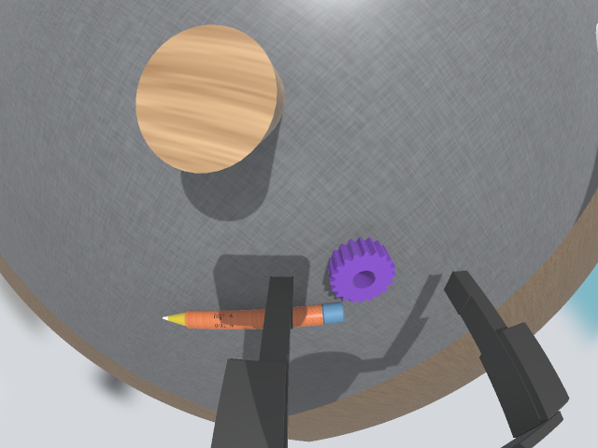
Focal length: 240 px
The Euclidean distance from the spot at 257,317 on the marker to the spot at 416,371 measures 107.1 inches.
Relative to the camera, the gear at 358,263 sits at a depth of 4.9 inches.
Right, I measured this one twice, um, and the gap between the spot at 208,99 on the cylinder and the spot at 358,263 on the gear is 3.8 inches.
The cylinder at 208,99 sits 2.1 inches from the camera.
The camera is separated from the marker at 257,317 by 5.5 inches.
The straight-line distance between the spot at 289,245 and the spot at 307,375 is 6.2 inches.
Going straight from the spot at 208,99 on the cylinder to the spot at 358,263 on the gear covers 3.8 inches.
